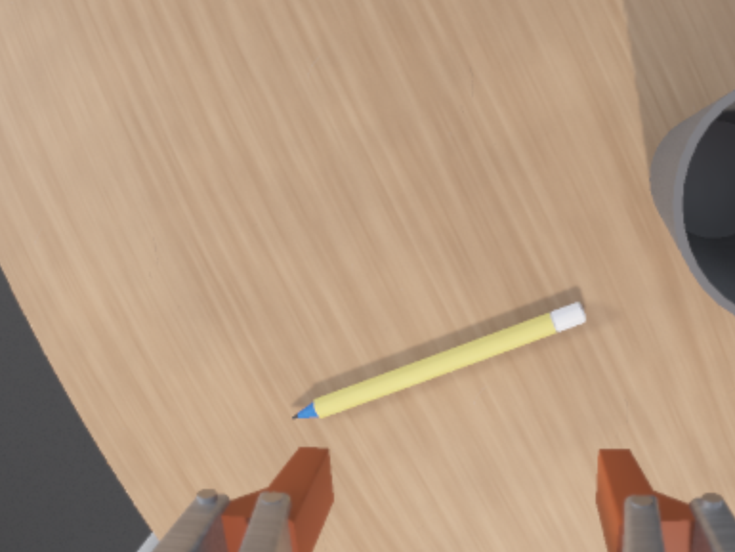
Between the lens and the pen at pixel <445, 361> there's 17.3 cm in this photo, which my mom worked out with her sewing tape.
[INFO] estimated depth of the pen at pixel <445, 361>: 17.3 cm
